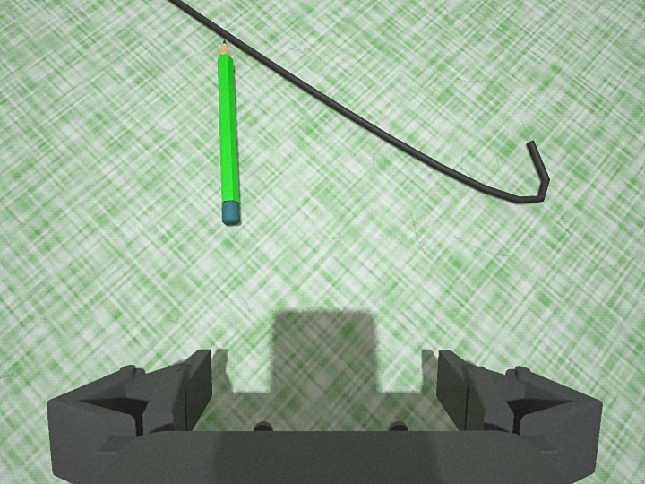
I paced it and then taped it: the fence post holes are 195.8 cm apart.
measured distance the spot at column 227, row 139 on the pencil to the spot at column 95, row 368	12.7 cm
